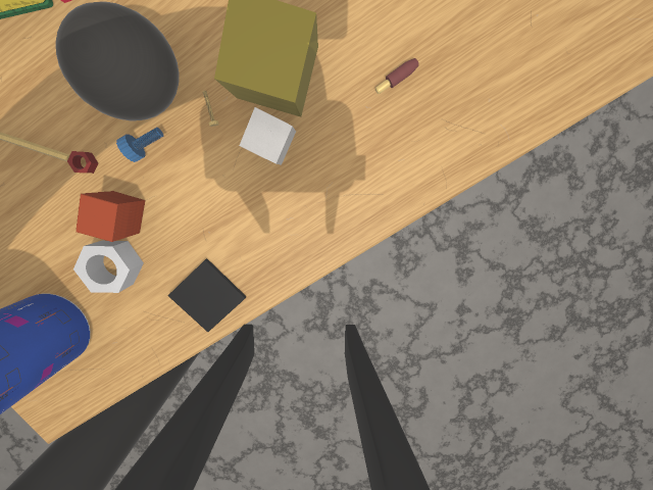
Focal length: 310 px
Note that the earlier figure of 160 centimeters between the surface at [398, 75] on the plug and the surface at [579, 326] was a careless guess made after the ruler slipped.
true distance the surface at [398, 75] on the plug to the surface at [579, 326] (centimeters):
140.3
